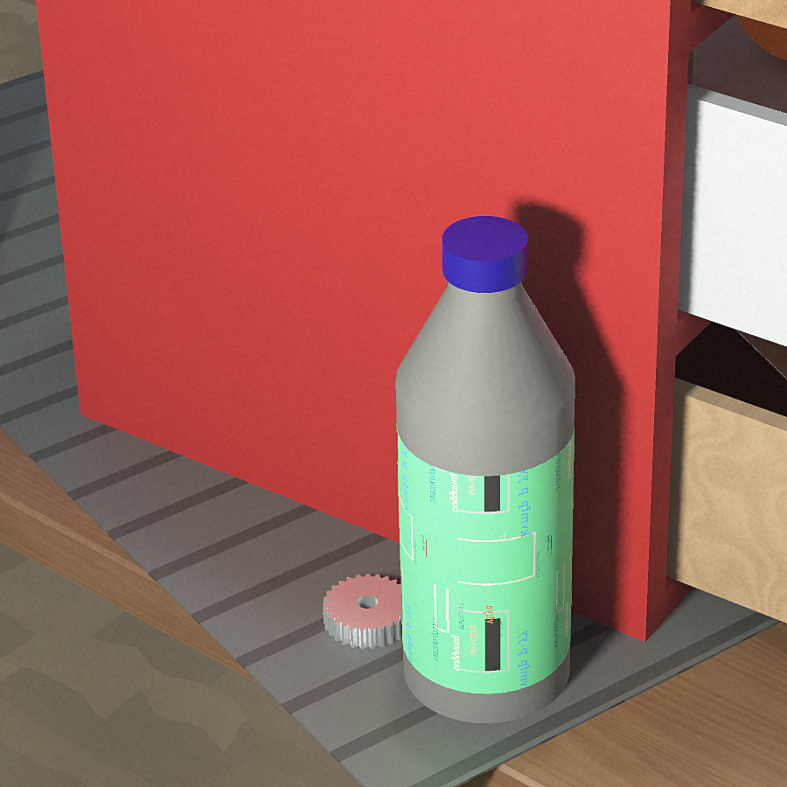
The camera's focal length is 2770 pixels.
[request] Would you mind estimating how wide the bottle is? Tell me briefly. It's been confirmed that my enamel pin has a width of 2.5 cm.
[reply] The span of the bottle from edge to edge is 6.4 cm.
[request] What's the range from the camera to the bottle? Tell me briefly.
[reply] The z-distance from the camera to the bottle is 98.9 cm.
